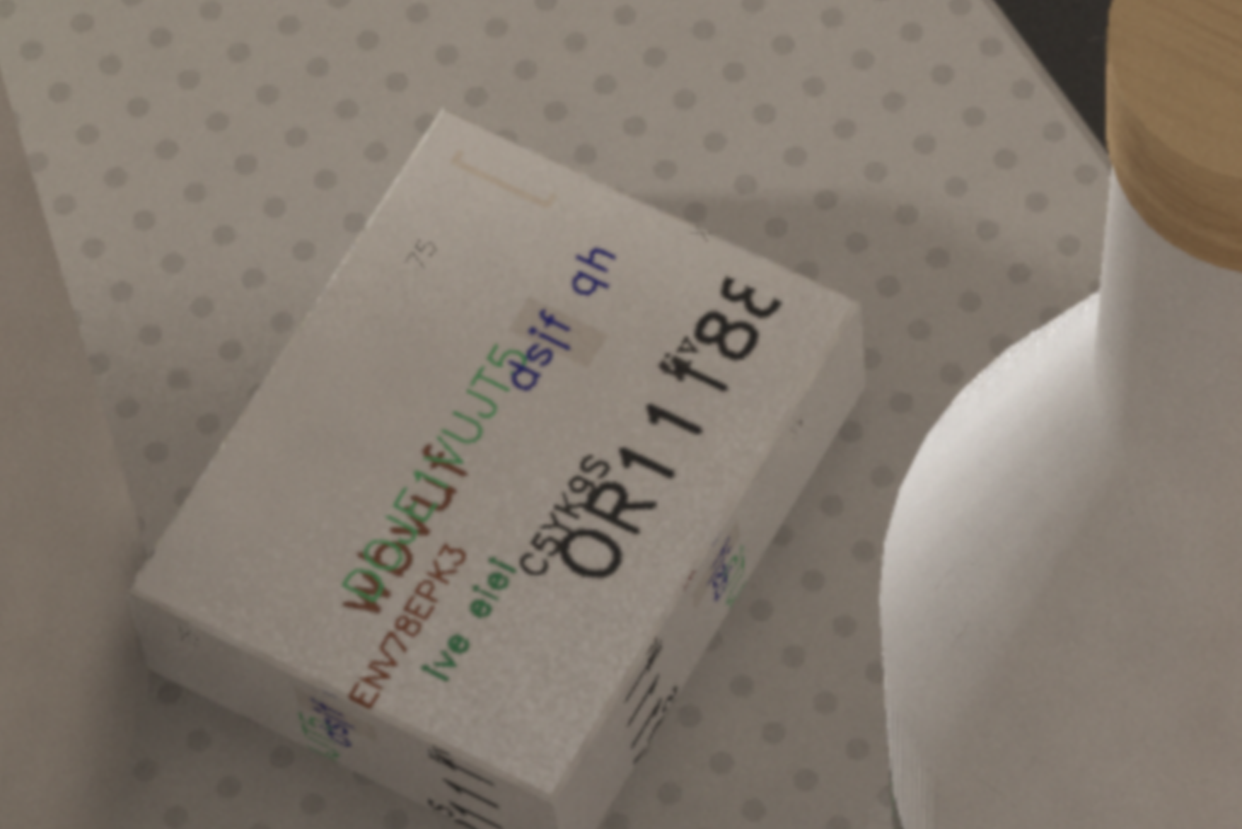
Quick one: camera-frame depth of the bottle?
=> 610 mm, roughly.
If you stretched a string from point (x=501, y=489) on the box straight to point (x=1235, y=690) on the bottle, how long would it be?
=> Roughly 241 mm in a straight line.
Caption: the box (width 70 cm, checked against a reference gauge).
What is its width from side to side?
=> About 70 mm, going by the photo. Is 70 cm a typo?
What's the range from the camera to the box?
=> It's roughly 833 mm from the lens.
